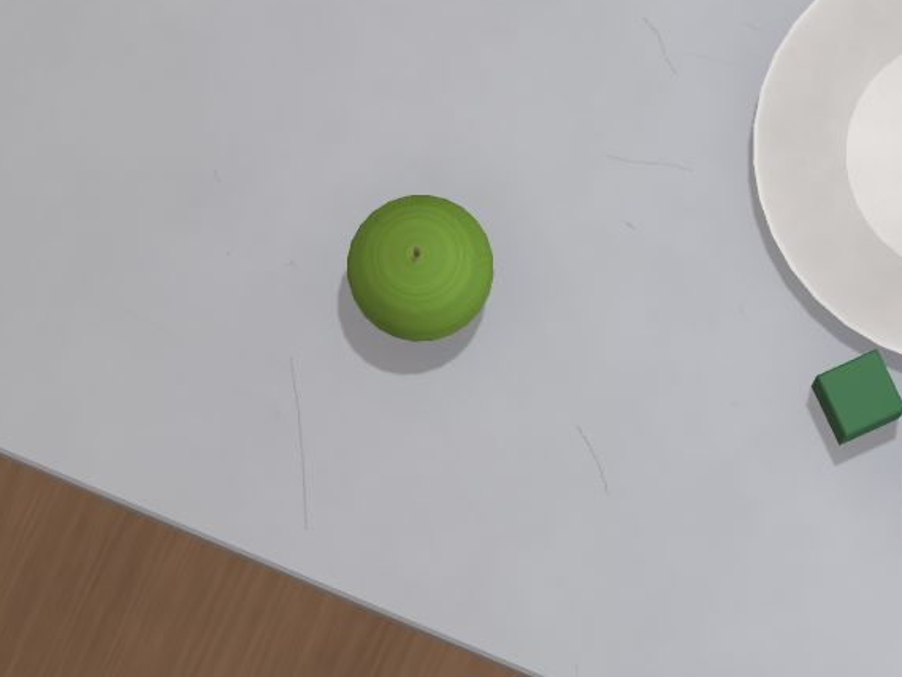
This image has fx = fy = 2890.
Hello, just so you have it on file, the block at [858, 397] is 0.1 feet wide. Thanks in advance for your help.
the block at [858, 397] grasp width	0.1 feet.
